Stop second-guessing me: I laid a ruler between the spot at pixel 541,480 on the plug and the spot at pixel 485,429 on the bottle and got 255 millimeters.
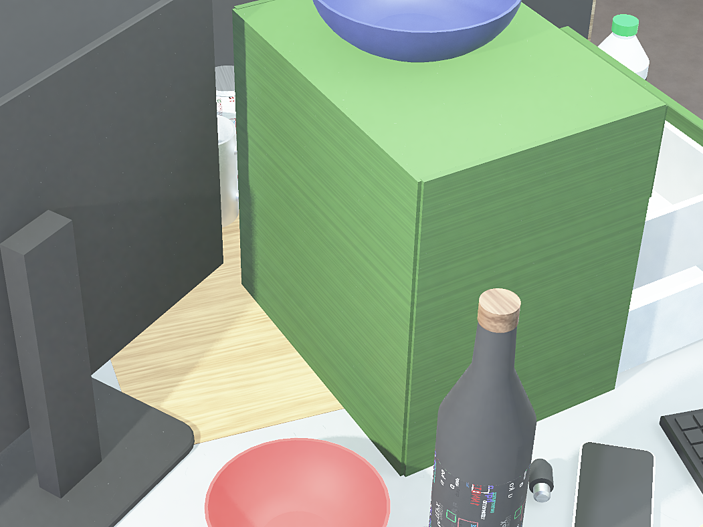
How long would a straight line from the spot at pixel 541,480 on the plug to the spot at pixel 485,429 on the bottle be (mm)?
255 millimeters
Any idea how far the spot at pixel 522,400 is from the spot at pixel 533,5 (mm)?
Straight line: 1079 millimeters.
